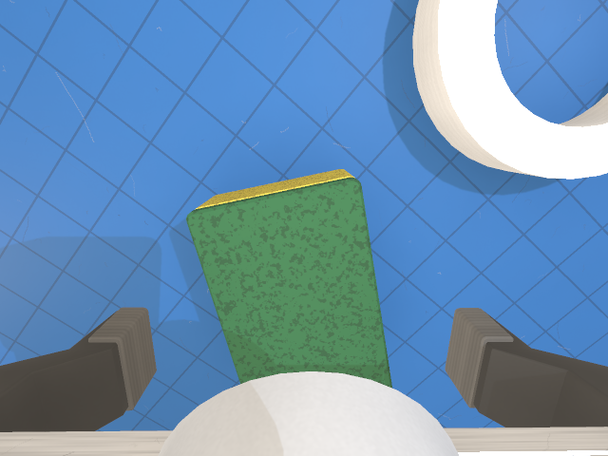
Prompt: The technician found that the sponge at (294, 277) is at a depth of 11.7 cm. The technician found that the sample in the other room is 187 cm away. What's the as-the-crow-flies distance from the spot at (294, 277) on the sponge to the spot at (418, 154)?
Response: About 8 cm

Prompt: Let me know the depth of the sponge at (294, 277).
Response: 11.7 cm

